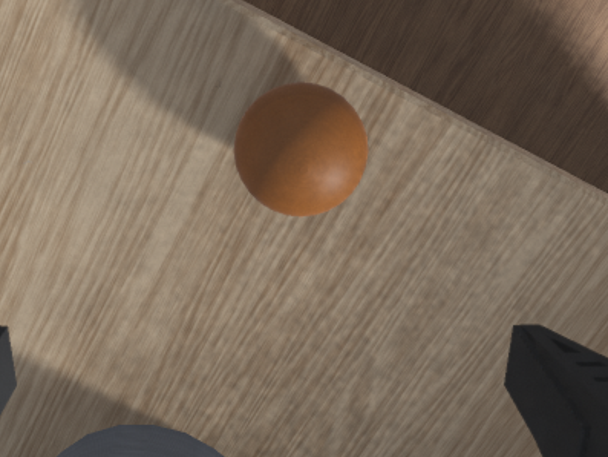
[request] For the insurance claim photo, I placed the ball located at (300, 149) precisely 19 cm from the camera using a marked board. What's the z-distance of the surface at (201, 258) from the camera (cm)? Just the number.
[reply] 25.2
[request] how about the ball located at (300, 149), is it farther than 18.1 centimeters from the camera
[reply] Yes.
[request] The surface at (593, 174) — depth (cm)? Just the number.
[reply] 99.5
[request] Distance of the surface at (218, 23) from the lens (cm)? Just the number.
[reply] 21.6
